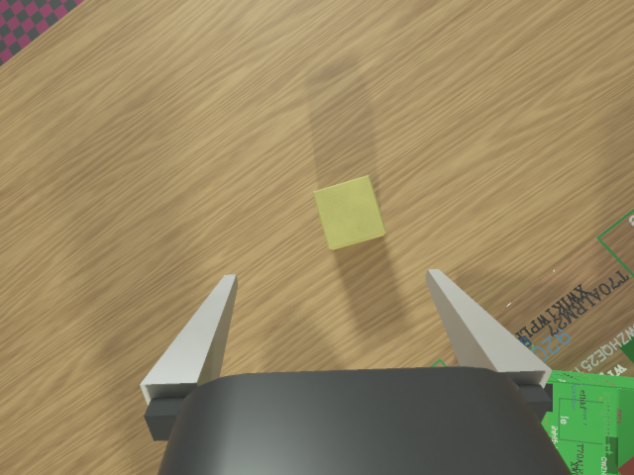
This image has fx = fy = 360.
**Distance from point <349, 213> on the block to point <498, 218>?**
roughly 11.8 centimetres

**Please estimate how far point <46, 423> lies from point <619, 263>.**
47 centimetres or so.

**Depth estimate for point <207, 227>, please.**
Estimated at 29.6 centimetres.

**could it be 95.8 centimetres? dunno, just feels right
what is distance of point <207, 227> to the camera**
Looks like 29.6 centimetres.

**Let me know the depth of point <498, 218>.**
Around 26.7 centimetres.

